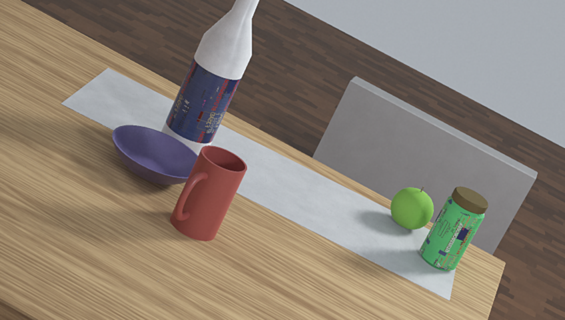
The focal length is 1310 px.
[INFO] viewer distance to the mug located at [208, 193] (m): 1.72
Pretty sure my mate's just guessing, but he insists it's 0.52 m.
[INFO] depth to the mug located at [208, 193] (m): 1.72
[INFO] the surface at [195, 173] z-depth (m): 1.73
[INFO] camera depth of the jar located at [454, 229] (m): 1.97
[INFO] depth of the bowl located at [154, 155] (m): 1.91
